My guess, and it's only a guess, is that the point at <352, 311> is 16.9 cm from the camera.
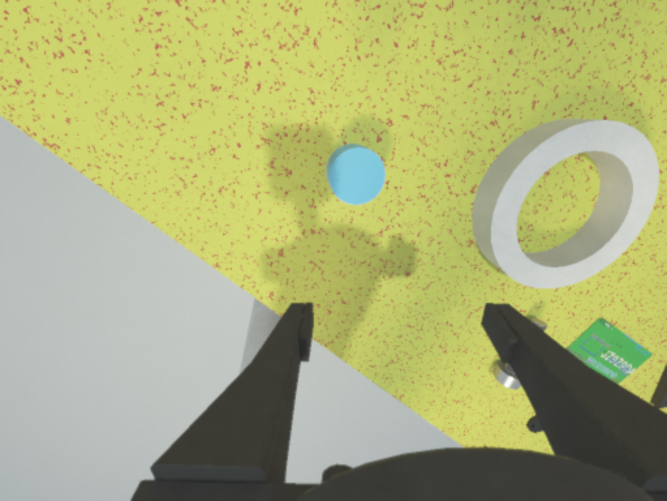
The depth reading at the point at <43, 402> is 107.7 cm.
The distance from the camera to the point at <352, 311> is 24.4 cm.
